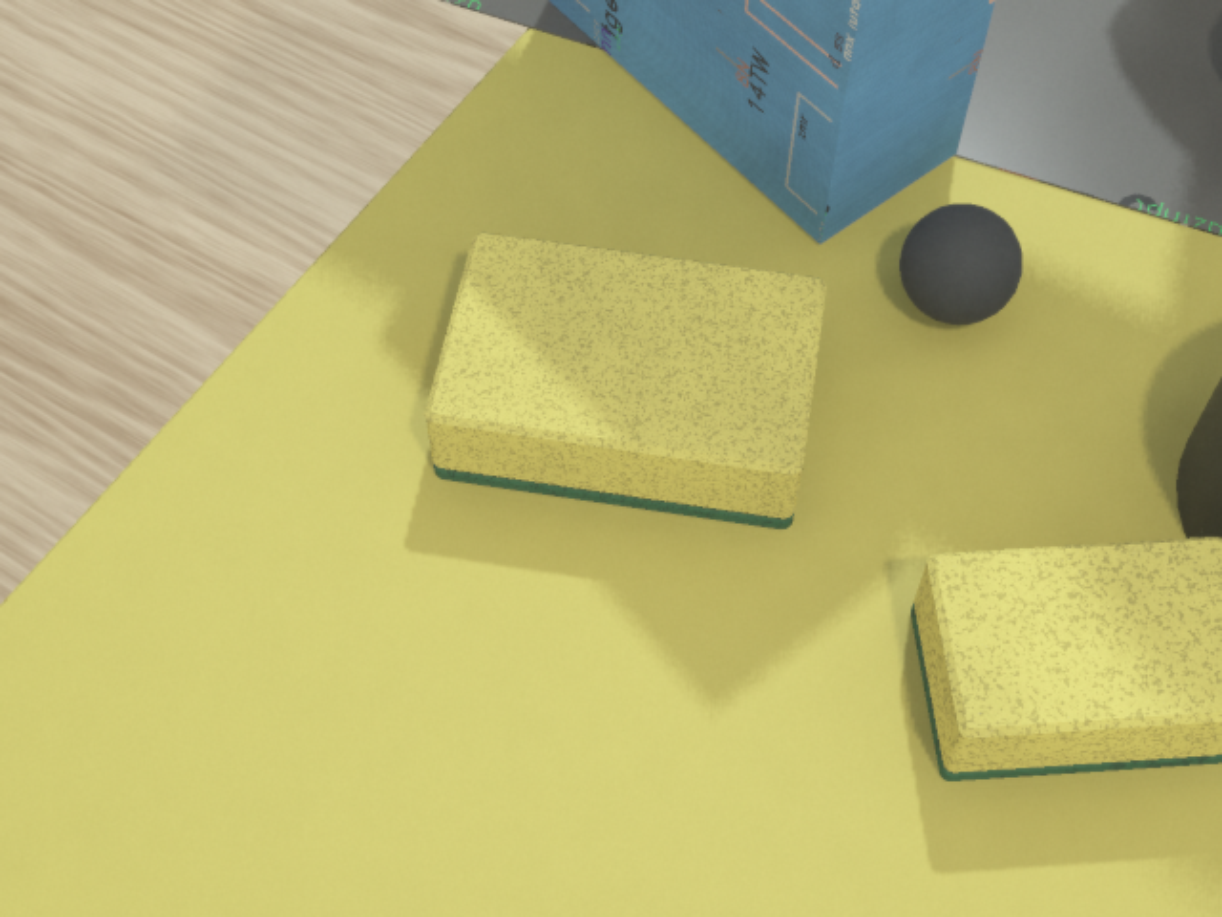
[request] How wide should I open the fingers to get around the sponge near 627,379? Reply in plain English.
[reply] Approximately 0.08 m.
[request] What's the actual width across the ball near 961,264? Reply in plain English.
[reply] I'd estimate 0.039 m.
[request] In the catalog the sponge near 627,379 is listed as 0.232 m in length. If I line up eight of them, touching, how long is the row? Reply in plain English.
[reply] That would be 1.856 m.
